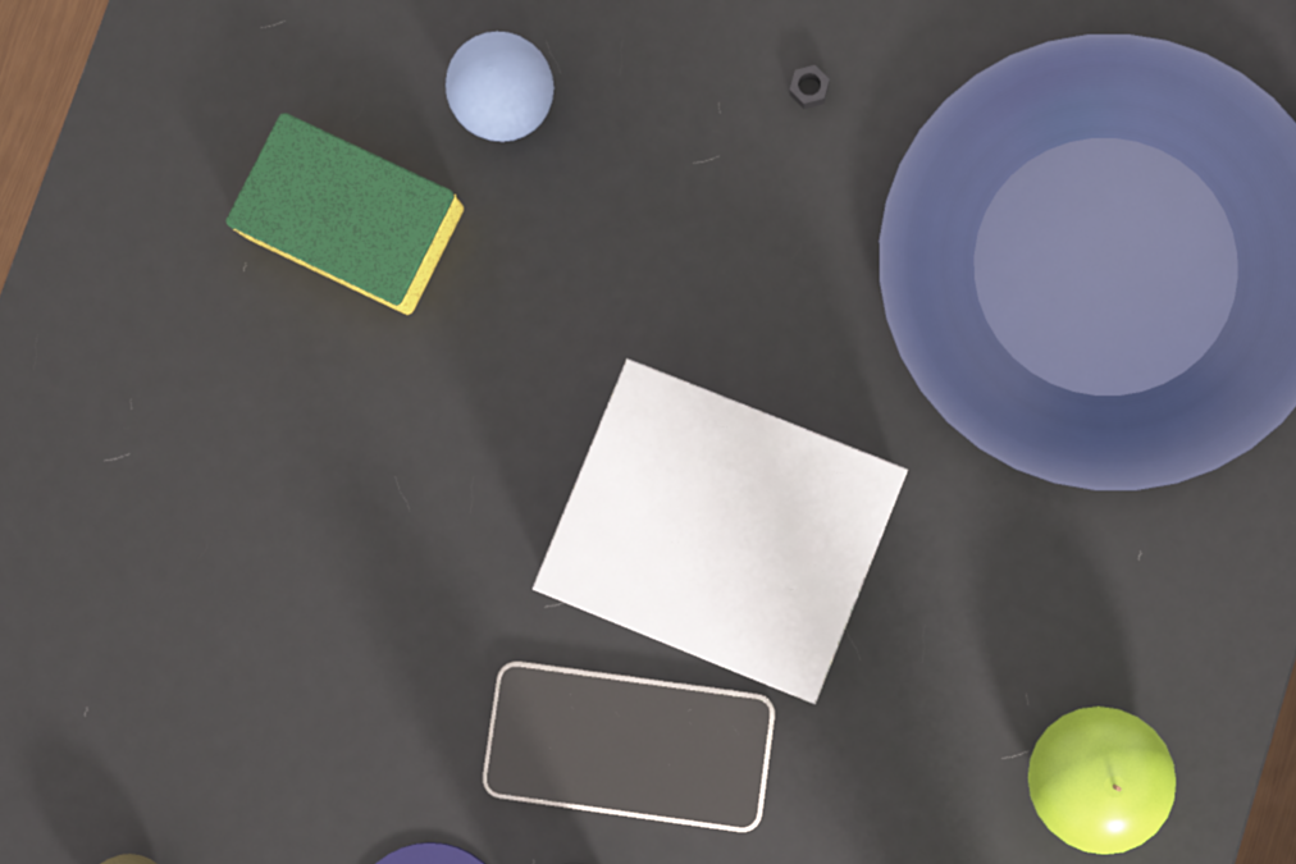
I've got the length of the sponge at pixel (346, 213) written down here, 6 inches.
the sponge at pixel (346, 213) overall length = 6 inches
